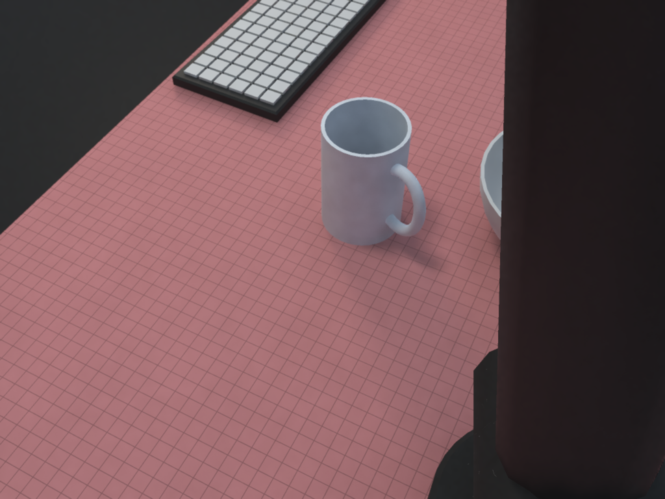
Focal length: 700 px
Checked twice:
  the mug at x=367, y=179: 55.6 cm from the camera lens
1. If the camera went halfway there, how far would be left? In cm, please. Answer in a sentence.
That comes to 27.8 cm.
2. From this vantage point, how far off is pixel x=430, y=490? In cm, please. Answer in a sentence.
Pixel x=430, y=490 sits 44.9 cm from the camera.
